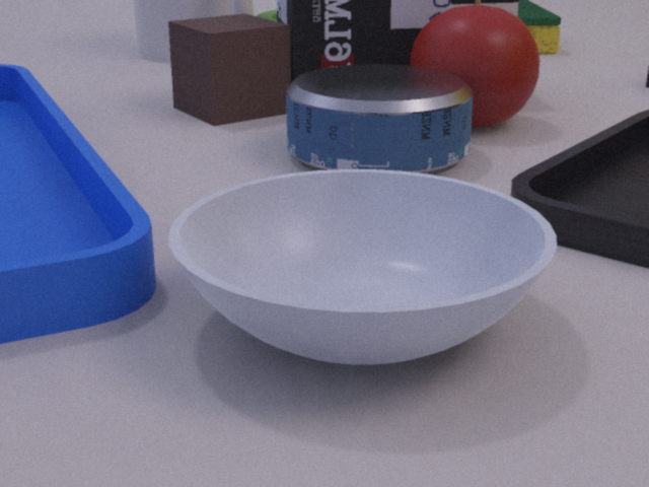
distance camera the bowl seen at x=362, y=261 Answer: 31.2 cm
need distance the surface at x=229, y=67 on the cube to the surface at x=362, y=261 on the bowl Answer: 20.9 cm
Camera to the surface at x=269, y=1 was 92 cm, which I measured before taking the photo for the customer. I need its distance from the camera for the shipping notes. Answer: 92 cm
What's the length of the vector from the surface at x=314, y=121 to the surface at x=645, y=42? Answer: 40.8 cm
